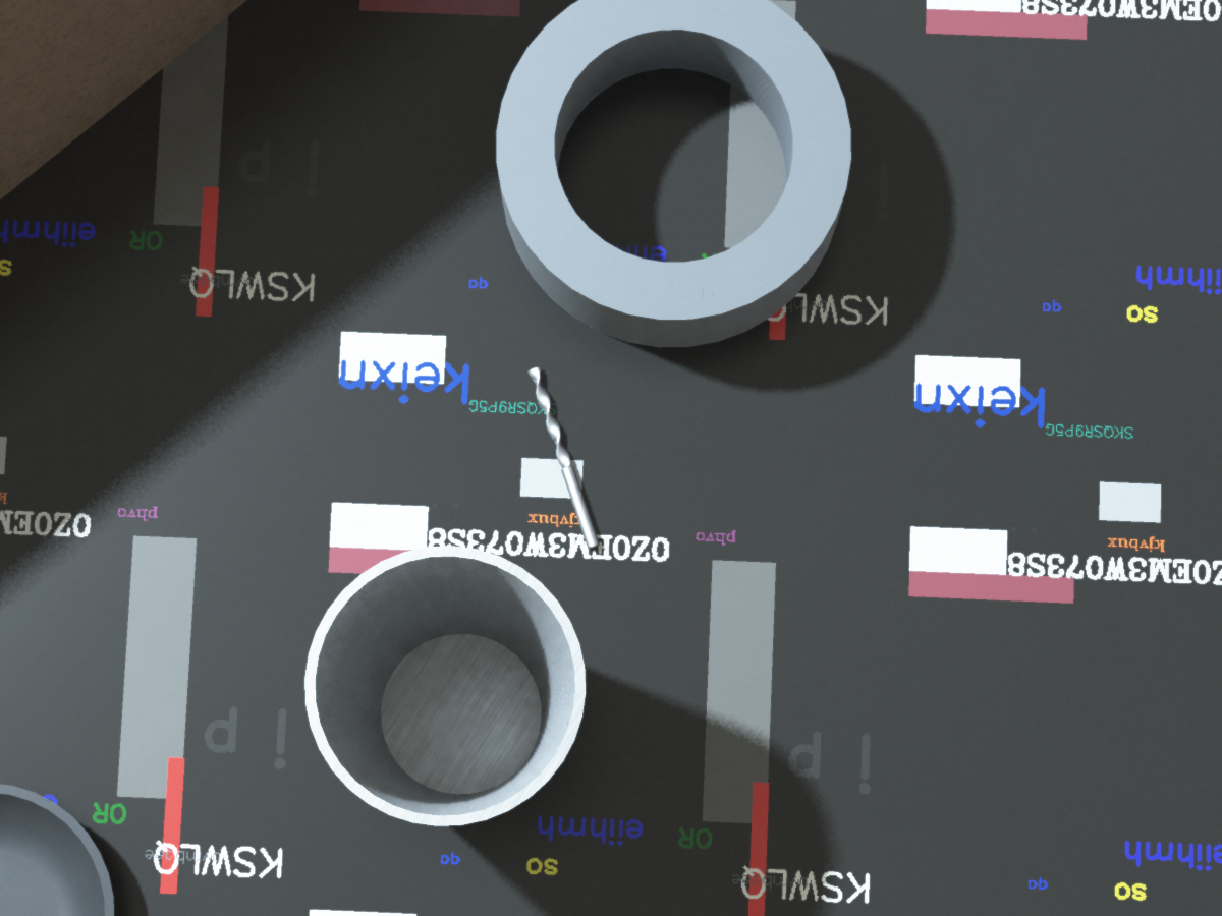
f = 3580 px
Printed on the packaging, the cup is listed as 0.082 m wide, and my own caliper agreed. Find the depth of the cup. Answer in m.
1.156 m from the camera.

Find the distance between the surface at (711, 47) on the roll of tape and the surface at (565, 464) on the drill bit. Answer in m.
It comes to 0.143 m.

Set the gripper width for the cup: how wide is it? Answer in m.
The stated value is 0.082 m.

